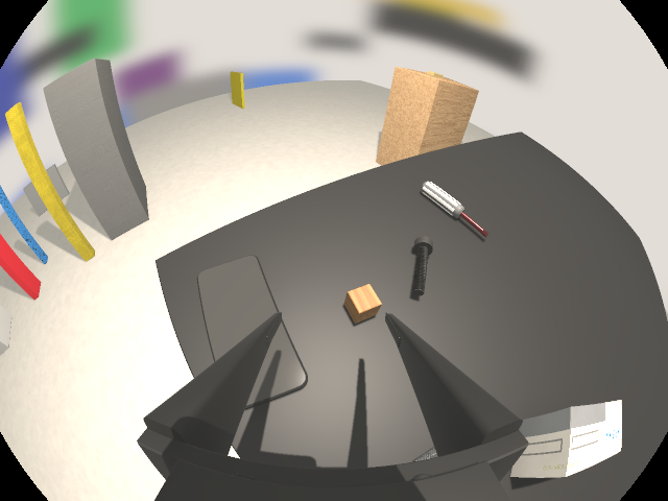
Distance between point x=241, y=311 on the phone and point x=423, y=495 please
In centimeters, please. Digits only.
19.8
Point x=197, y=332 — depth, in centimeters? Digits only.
18.3
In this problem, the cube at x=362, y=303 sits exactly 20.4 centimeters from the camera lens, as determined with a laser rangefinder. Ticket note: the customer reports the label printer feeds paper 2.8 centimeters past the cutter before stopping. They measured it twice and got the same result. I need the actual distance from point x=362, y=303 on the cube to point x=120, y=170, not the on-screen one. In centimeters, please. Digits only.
144
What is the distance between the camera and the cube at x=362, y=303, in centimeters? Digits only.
20.4
